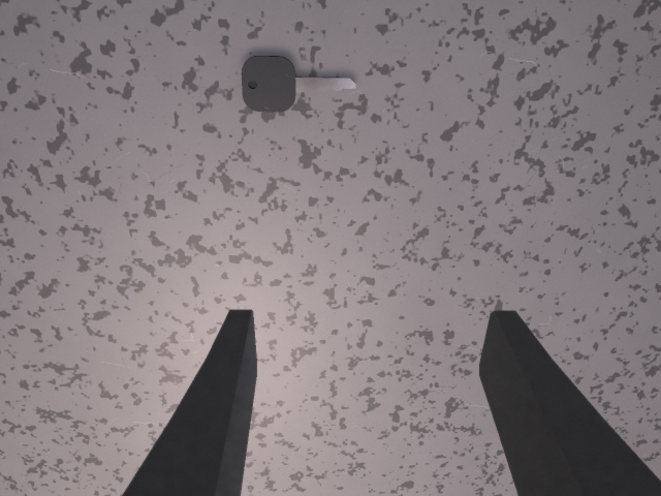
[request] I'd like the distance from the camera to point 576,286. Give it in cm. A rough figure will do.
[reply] approximately 31 cm
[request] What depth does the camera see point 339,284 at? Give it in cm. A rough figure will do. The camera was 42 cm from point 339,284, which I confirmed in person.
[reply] 42 cm
